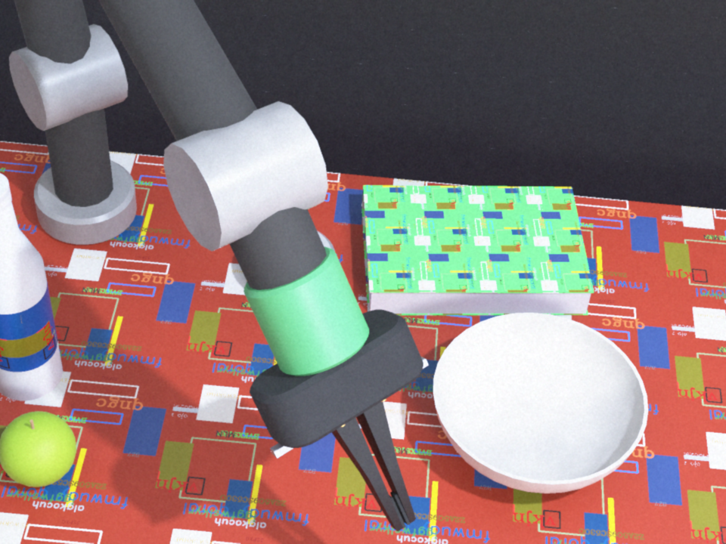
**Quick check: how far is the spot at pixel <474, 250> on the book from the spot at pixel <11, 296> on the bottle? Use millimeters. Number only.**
441

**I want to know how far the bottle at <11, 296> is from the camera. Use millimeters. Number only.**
1102

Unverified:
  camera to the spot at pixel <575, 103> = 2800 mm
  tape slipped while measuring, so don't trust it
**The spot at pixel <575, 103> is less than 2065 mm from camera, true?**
Yes

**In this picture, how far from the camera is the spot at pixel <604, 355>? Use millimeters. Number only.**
1204

